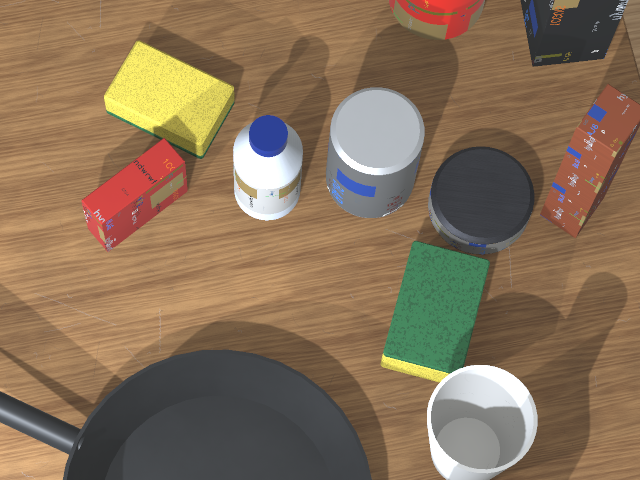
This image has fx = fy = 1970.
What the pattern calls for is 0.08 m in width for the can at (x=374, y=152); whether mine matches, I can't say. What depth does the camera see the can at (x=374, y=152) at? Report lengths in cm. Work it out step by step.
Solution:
Actual size ≈ 7.1 cm
Opposite edges: (328, 145), (418, 160)
Apparent size = √((418 - 328)² + (160 - 145)²) = 91 px
Distance from the camera = focal length · actual size / apparent size = 1970 · 7.1 / 91 = 153.7 cm
